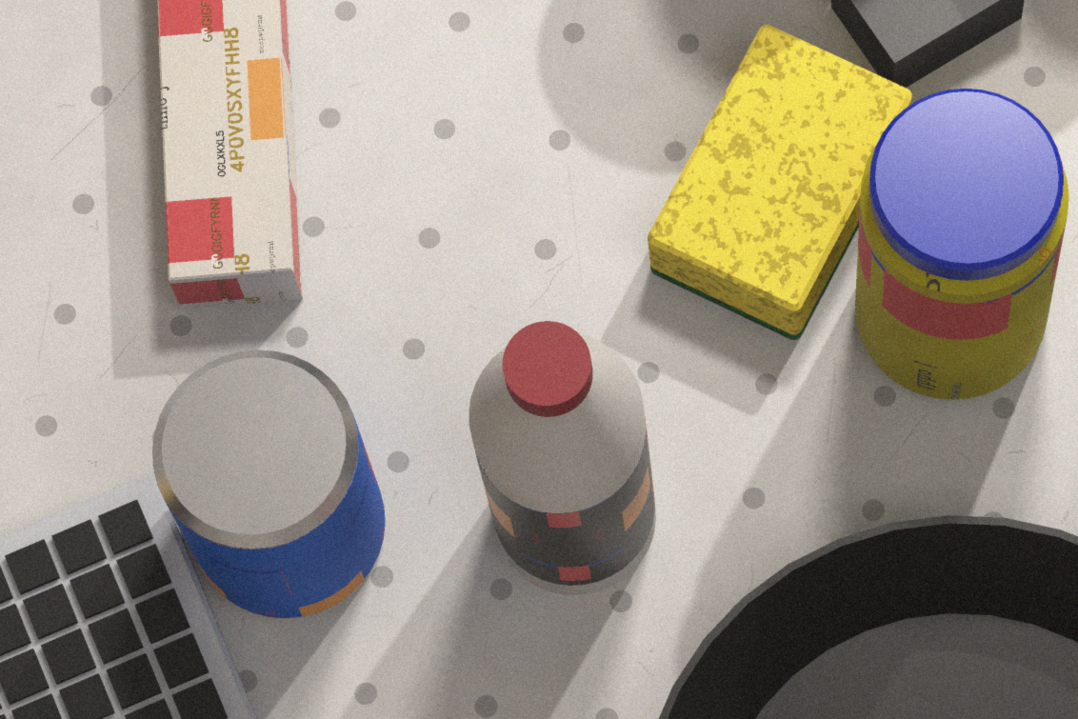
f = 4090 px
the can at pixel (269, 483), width Around 0.07m, I'd say.
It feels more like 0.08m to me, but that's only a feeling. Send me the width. Just about 0.07m.
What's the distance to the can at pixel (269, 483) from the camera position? The camera is 1.46m from the can at pixel (269, 483).
